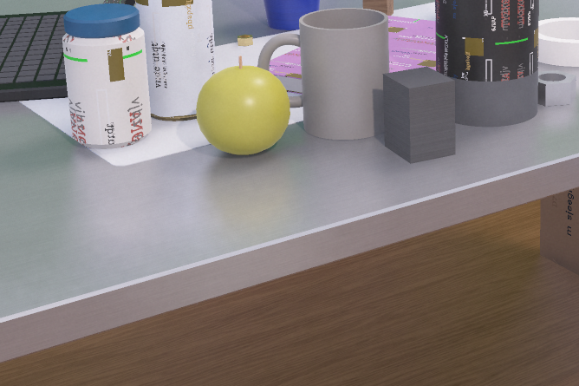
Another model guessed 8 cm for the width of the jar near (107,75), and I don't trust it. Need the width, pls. about 6.4 cm
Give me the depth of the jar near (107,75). about 97.7 cm
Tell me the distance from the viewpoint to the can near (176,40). about 103.8 cm
